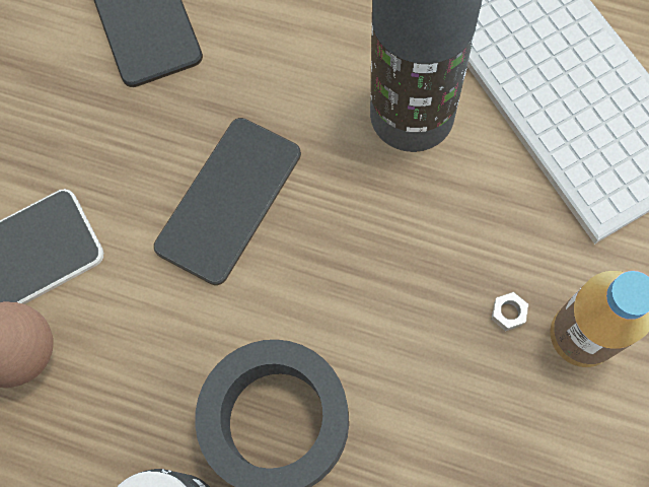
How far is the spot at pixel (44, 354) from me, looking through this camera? 63.9 cm
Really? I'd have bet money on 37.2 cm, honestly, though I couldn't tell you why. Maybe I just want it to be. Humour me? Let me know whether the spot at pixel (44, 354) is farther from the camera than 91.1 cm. no
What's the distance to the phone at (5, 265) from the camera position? 69.5 cm
